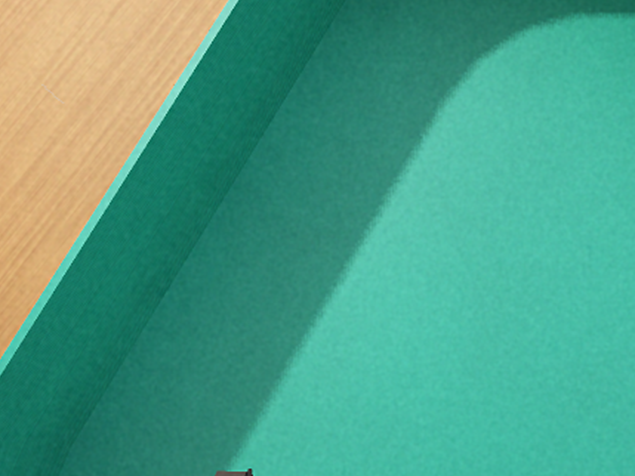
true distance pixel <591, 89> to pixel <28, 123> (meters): 0.16
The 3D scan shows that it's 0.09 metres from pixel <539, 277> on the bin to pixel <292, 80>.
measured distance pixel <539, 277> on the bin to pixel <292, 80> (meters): 0.09
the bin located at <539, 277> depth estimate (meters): 0.28
